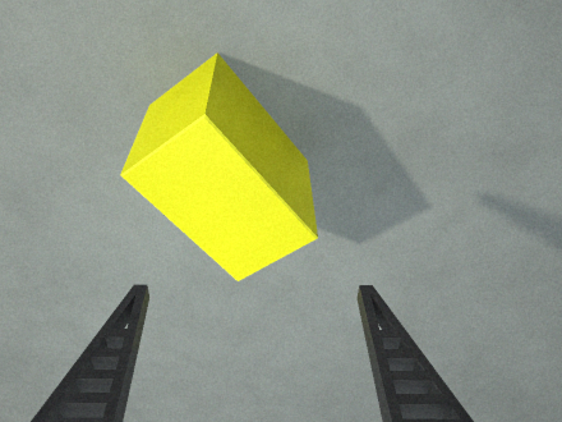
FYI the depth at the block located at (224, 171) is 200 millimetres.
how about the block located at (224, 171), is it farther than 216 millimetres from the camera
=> no
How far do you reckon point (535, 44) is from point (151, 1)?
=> 183 millimetres
